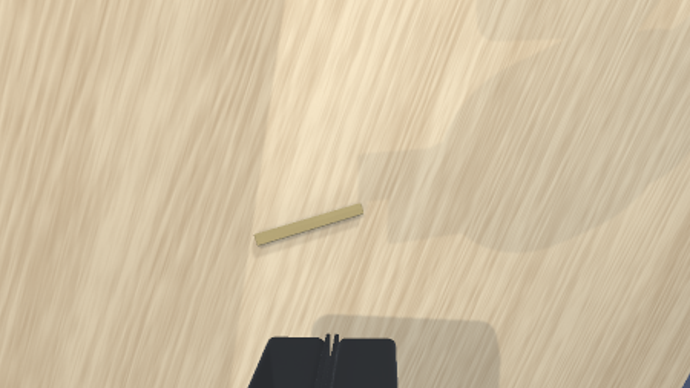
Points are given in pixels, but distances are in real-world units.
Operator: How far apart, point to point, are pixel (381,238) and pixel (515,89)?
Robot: 82mm.
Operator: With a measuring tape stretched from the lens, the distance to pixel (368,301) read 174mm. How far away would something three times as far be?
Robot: 522mm.
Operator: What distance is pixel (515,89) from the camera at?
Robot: 167mm.
